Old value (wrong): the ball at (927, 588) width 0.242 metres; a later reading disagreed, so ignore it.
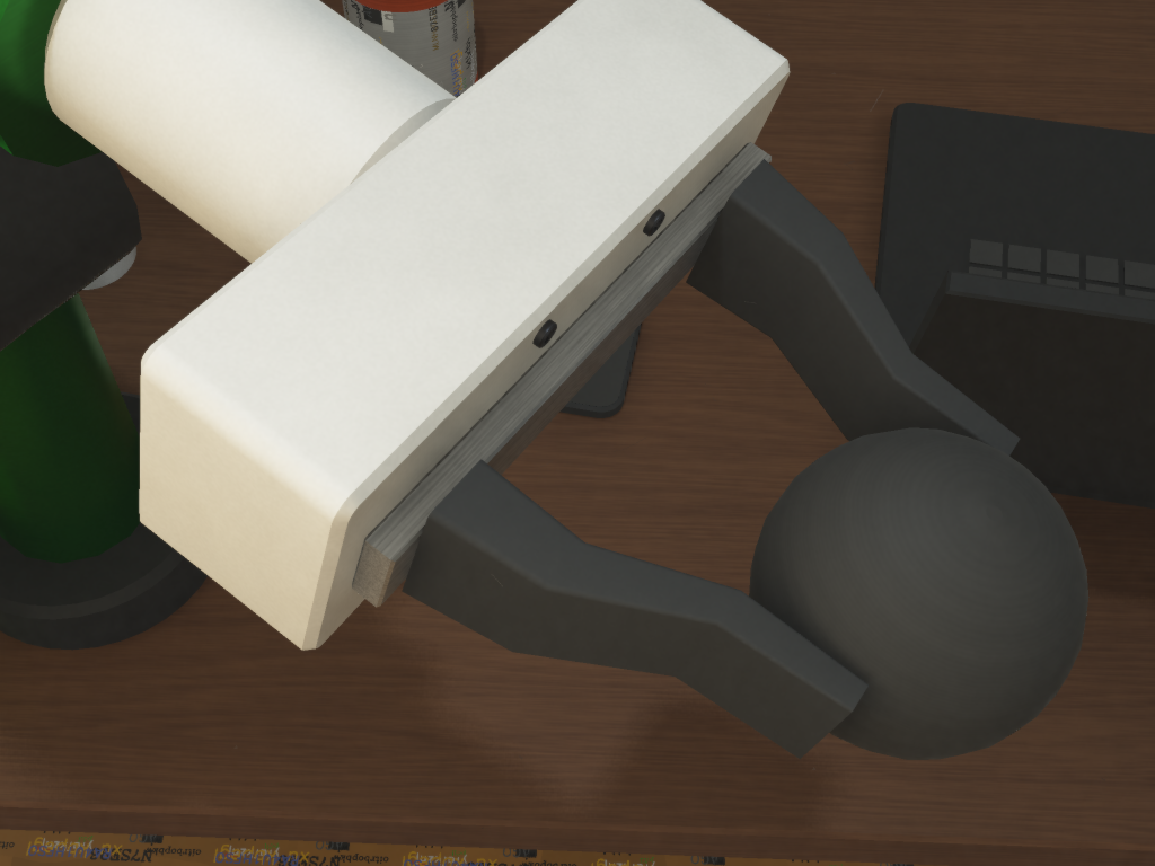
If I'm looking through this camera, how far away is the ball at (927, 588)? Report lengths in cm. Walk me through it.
Actual span ≈ 4.6 cm
Edge pixels: (823, 650), (1062, 509)
Span in the image = √((1062 - 823)² + (650 - 509)²) = 277 px
Focal length ≈ 1450 px
Depth = focal length × actual span / span in the image = 1450 × 4.6 / 277 = 24.1 cm
